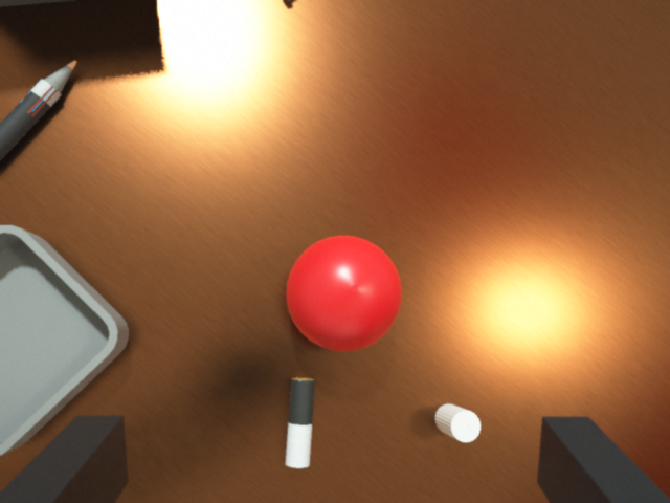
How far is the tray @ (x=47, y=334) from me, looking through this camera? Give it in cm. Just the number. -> 30.2
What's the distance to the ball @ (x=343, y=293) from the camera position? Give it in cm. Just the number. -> 26.8
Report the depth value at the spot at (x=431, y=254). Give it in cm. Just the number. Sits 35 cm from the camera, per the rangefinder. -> 35
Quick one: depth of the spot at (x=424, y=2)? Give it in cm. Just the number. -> 37.8
